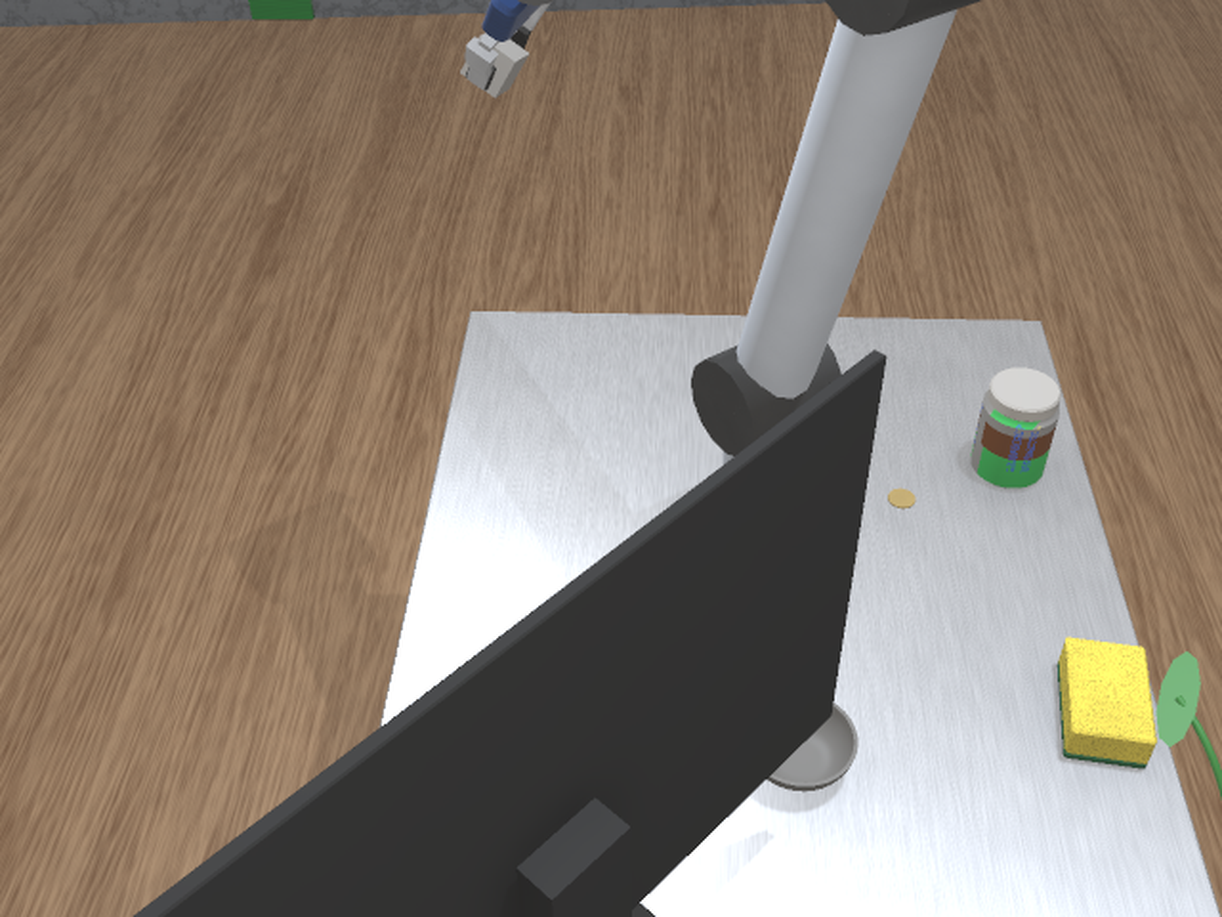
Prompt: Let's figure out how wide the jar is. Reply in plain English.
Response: Width-wise, the jar comes in at 65 millimeters.

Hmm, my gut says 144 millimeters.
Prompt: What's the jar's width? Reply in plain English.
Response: The width across the jar works out to 65 millimeters.

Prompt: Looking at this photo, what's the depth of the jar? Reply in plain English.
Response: In camera coordinates, the jar has a depth of 1188 millimeters.

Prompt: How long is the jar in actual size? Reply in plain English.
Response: The span of the jar along its longest direction is 110 millimeters.

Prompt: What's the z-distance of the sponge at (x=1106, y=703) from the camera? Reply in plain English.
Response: In camera coordinates, the sponge at (x=1106, y=703) has a depth of 1018 millimeters.

